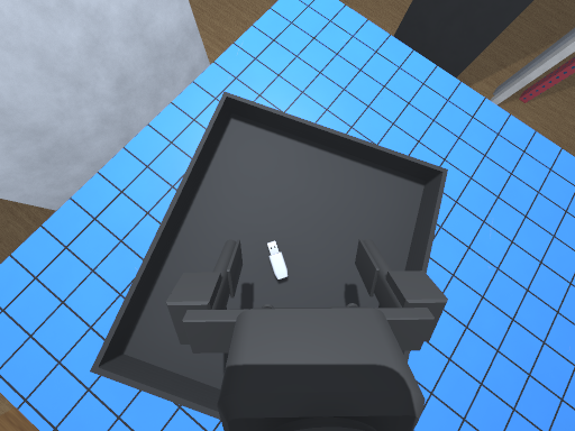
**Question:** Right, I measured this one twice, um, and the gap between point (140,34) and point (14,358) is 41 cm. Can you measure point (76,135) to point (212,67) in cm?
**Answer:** around 30.9 cm

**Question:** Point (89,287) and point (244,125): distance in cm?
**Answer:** around 15.9 cm

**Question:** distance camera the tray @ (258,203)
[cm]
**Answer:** around 16.3 cm

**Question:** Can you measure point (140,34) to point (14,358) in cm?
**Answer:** 41 cm

